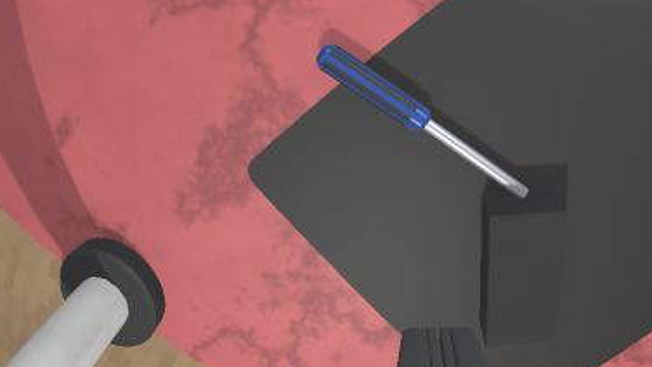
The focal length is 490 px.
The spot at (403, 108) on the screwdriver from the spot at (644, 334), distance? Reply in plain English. About 26.4cm, straight-line.
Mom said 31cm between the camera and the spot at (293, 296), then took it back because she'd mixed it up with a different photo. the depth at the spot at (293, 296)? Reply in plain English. Looks like 33.9cm.
